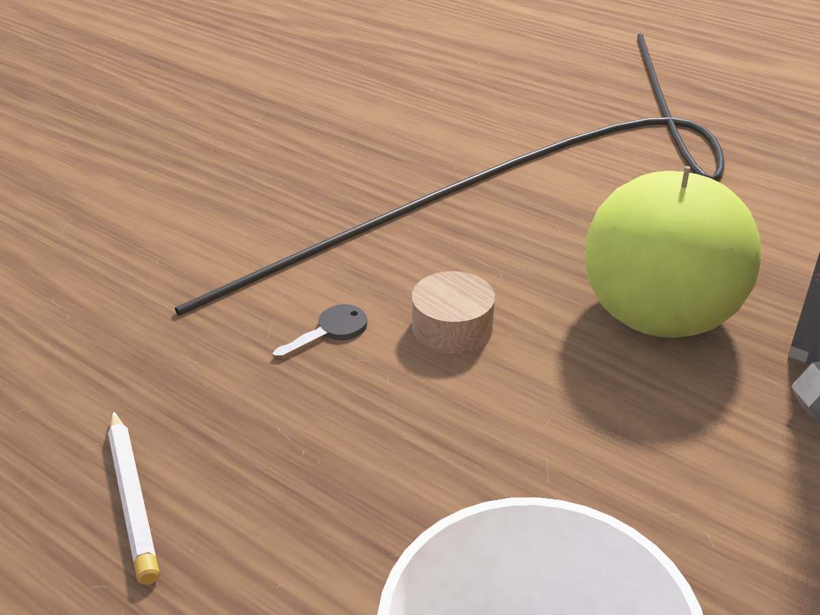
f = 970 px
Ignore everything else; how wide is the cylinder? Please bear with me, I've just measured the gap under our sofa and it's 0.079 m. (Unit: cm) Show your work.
Distance from the camera ≈ 47.1 cm
Opposite edges: (412, 312), (493, 312)
Apparent size = 493 - 412 = 81 px
Real size = distance from the camera · apparent size / focal length = 47.1 · 81 / 970 = 3.9 cm
